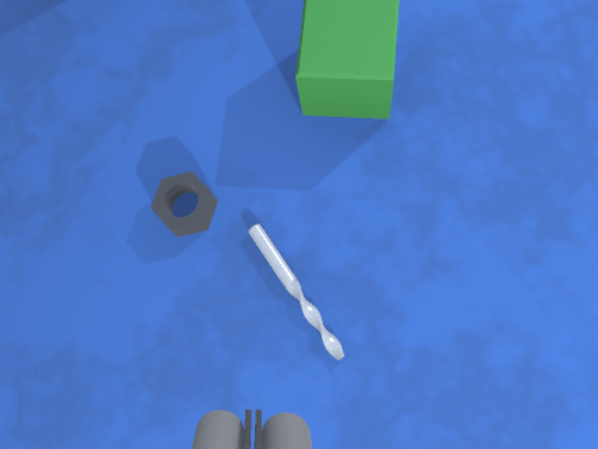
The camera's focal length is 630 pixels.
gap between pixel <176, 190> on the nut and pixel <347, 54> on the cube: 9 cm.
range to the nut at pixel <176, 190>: 27 cm
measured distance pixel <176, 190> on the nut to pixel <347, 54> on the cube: 9 cm
